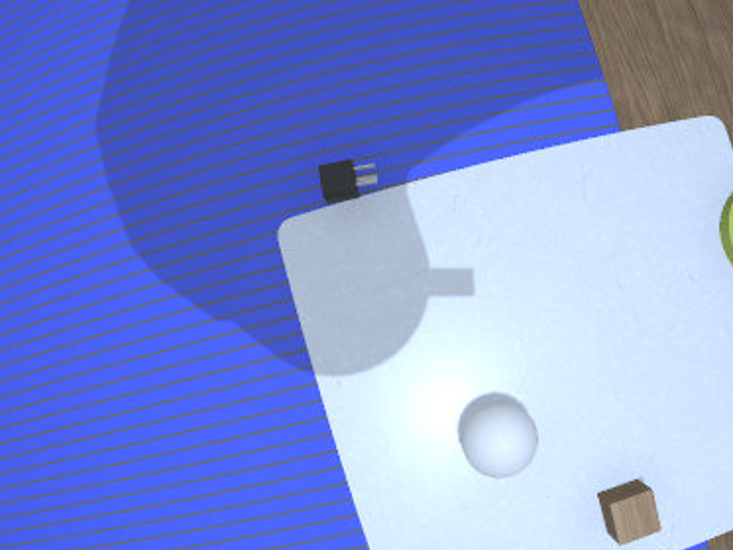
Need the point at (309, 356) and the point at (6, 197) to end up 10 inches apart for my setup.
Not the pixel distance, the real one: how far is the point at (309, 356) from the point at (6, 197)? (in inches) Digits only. 13
